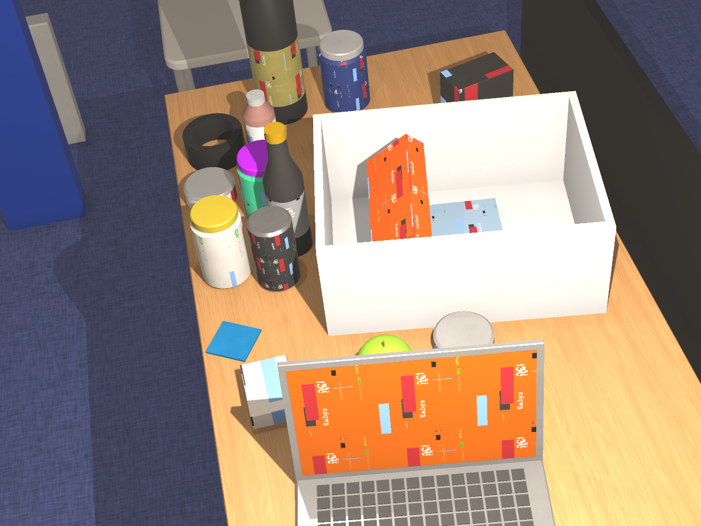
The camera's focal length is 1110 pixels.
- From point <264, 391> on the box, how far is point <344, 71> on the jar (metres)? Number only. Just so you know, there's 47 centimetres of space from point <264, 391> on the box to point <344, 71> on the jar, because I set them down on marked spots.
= 0.47
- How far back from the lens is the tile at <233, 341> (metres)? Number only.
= 1.18
